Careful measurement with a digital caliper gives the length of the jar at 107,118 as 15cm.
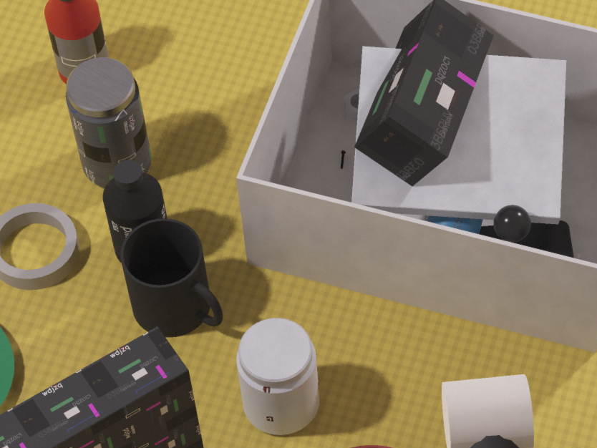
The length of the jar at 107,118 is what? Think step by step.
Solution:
True span = 15.0 cm (from the question)
There's nothing to calculate: the length is 15.0 cm.
